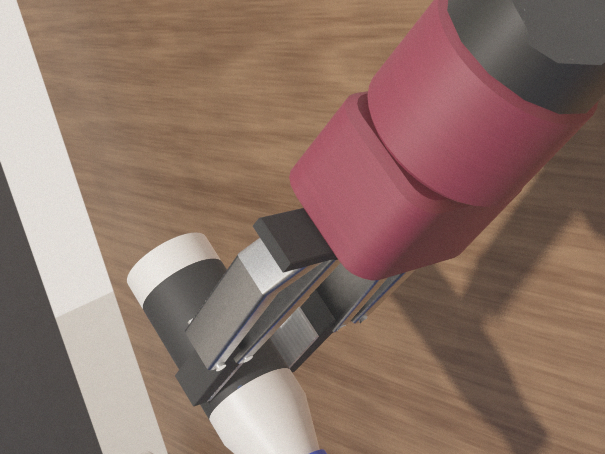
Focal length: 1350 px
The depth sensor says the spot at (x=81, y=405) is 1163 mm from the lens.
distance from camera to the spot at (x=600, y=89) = 449 mm.
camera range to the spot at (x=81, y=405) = 1163 mm.
